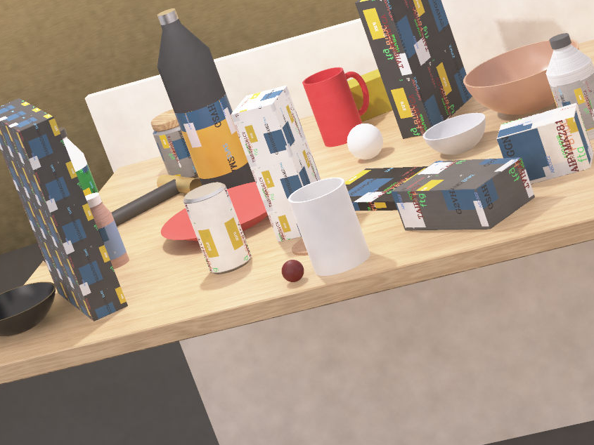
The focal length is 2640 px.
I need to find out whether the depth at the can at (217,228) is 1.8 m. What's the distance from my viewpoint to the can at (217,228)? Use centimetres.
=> Approx. 383 cm
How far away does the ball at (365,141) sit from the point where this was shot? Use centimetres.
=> Approx. 412 cm
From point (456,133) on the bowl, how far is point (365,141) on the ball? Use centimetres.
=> Approx. 15 cm
